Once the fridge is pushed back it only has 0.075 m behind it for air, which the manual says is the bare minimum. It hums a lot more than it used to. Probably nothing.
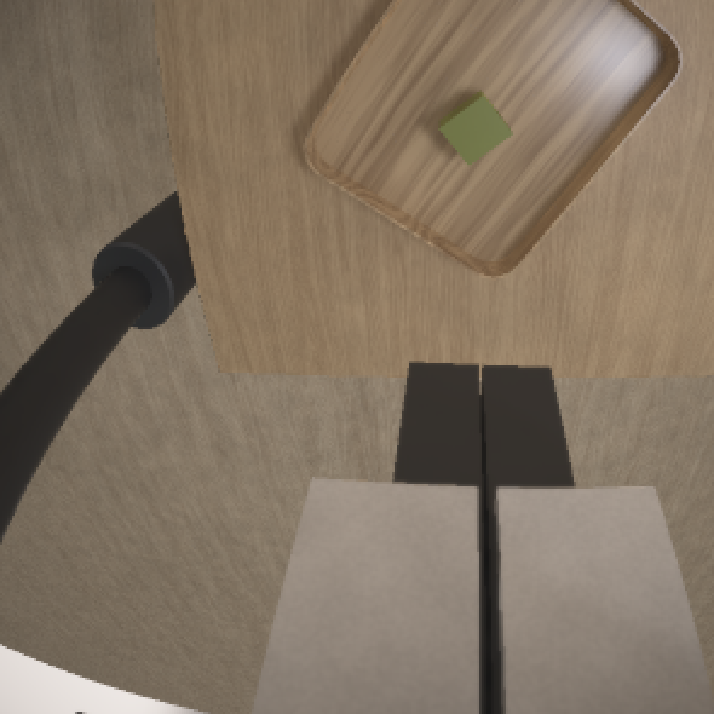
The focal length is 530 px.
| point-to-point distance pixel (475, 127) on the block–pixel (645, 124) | 0.14 m |
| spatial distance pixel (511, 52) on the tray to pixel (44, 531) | 2.76 m |
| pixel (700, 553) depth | 1.69 m |
